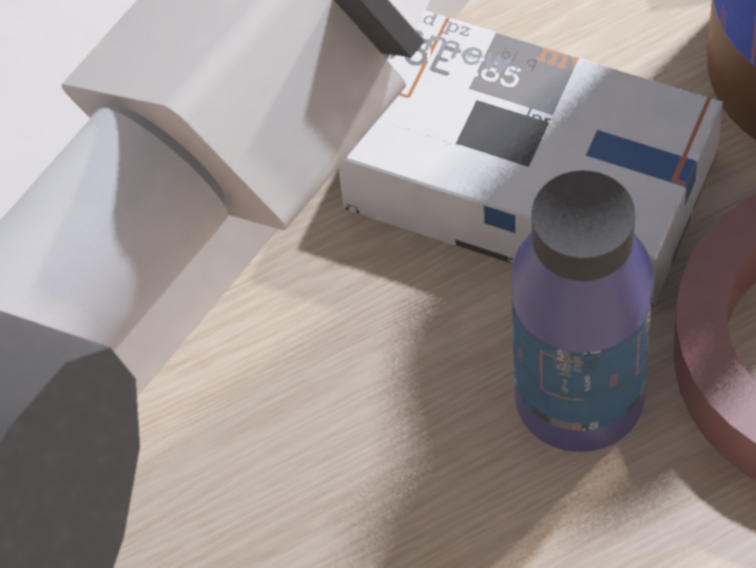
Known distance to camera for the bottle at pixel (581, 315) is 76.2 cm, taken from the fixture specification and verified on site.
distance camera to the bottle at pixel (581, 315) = 76.2 cm.
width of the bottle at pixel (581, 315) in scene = 4.1 cm.
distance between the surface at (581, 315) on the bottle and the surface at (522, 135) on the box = 11.1 cm.
